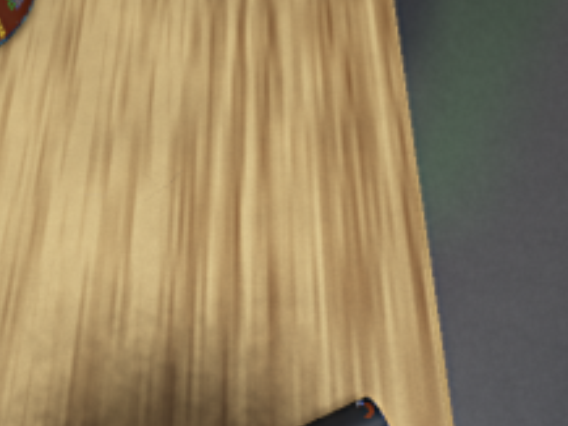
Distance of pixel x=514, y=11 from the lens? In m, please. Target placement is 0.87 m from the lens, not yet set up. 1.407
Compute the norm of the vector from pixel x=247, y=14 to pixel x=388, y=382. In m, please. 0.154
